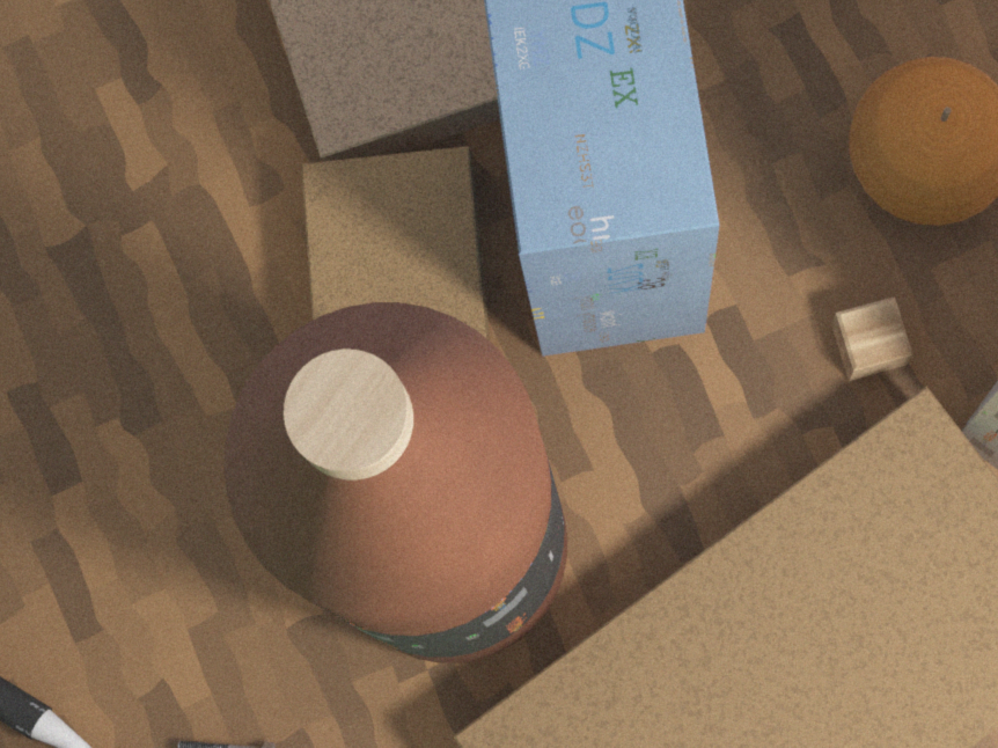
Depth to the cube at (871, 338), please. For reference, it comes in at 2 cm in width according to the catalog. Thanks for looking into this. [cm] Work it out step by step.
Actual size ≈ 2.0 cm (as stated)
Endpoints: (840, 348), (904, 328)
Apparent size = √((904 − 840)² + (348 − 328)²) = 67 px
Focal length ≈ 2210 px
Depth = focal length × actual size / apparent size = 2210 × 2.0 / 67 = 66.0 cm
